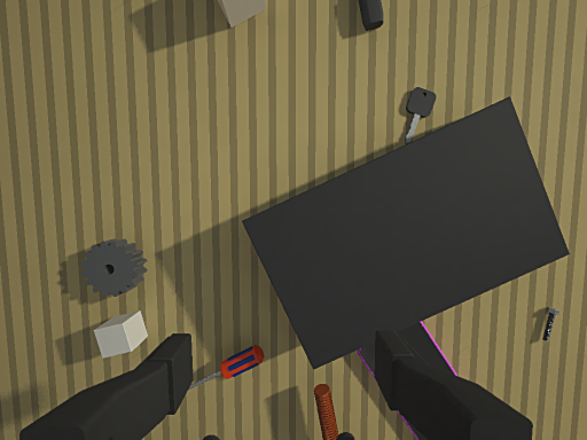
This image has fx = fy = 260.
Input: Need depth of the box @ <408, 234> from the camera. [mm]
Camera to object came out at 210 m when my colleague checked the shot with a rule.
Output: About 209 millimetres, going by the photo. Is 210 m a typo?
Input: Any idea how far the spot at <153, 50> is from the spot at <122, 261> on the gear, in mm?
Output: 194 millimetres
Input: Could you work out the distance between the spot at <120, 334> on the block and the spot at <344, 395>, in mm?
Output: 223 millimetres
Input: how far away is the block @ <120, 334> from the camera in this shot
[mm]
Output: 228 millimetres
